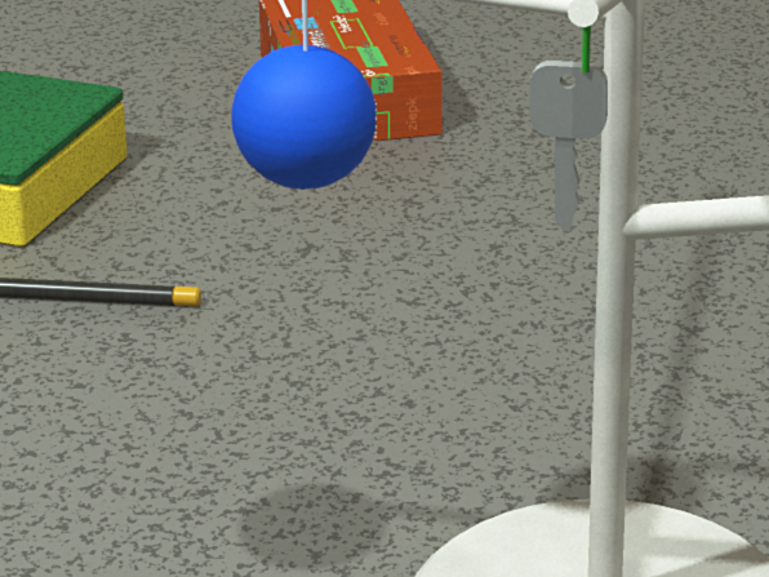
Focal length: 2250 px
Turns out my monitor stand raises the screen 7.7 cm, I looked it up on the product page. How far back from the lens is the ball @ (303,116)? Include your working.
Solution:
Physical span ≈ 4.2 cm
Edge pixels: (231, 117), (376, 117)
Apparent span = 376 - 231 = 145 px
Distance = focal length × physical span / apparent span = 2250 × 4.2 / 145 = 65.2 cm
